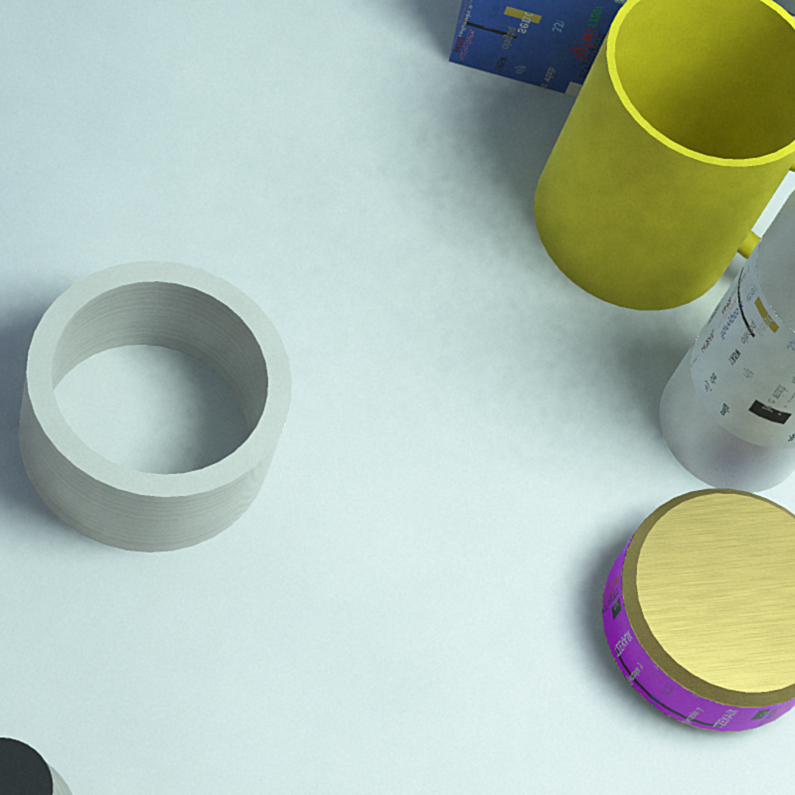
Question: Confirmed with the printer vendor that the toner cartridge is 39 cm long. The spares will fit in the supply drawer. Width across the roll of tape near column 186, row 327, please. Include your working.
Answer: Distance from the camera ≈ 82.2 cm
Edge pixels: (24, 389), (284, 424)
Span in the image = √((284 − 24)² + (424 − 389)²) = 262 px
Focal length ≈ 2370 px
Real span = distance from the camera × span in the image / focal length = 82.2 × 262 / 2370 = 9.1 cm
